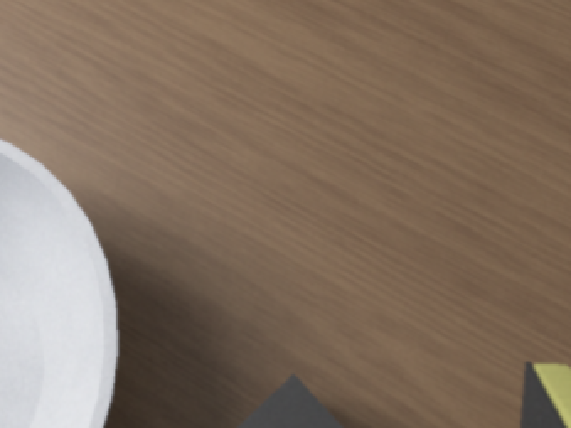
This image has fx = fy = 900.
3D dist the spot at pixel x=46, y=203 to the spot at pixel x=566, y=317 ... 5.1 inches
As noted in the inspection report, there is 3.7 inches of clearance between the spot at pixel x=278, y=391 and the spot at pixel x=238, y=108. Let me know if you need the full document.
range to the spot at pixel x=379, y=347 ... 9.5 inches
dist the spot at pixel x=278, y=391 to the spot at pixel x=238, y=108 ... 3.7 inches
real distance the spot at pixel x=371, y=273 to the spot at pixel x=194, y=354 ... 2.1 inches
